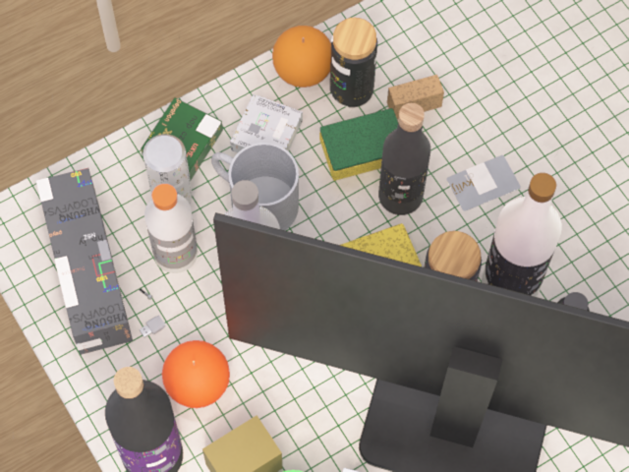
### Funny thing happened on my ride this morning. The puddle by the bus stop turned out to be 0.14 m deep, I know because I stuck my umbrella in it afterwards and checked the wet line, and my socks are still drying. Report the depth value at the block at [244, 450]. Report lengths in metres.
roughly 1.87 m

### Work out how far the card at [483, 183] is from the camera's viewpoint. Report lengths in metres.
roughly 2.09 m

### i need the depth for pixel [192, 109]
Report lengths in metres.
roughly 2.1 m

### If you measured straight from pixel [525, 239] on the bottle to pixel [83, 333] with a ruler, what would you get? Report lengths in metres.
roughly 0.55 m

